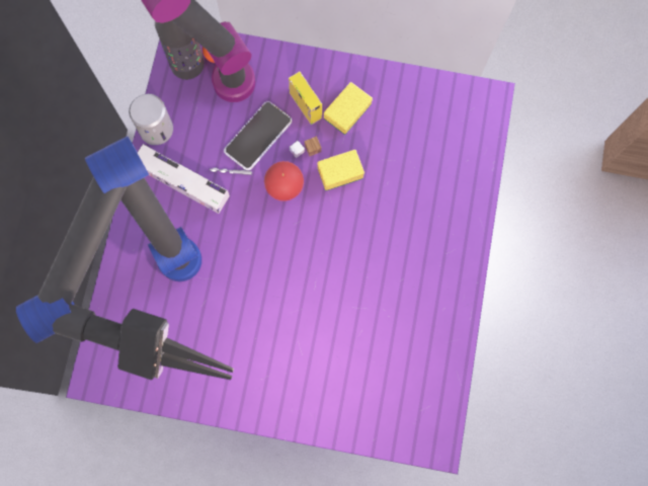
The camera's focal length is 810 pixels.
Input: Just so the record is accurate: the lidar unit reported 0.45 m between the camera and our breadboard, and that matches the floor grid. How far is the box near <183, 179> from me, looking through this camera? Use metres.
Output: 1.7 m.
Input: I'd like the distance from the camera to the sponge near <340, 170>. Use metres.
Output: 1.71 m.
